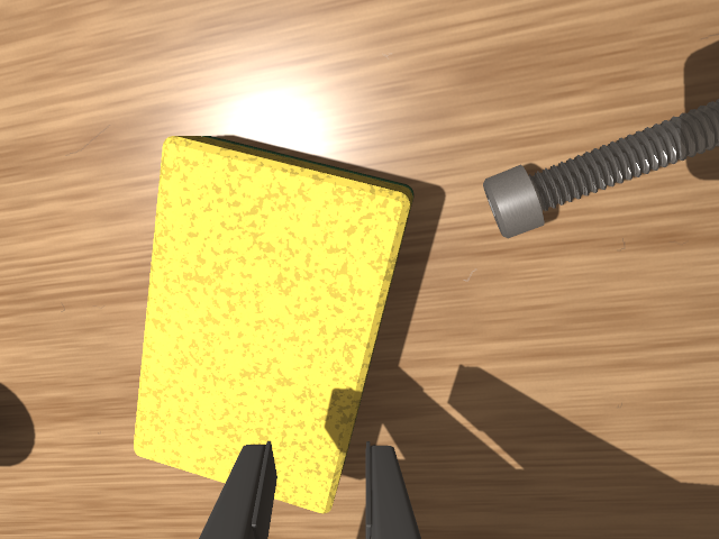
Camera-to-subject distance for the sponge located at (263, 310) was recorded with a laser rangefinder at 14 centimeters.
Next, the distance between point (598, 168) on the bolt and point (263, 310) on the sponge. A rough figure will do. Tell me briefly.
10 centimeters
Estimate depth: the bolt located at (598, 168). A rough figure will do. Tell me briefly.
It's 13 centimeters away.
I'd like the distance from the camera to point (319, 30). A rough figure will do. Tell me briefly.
The camera is 14 centimeters from point (319, 30).
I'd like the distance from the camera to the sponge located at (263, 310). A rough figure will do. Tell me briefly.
According to the information above, 14 centimeters.
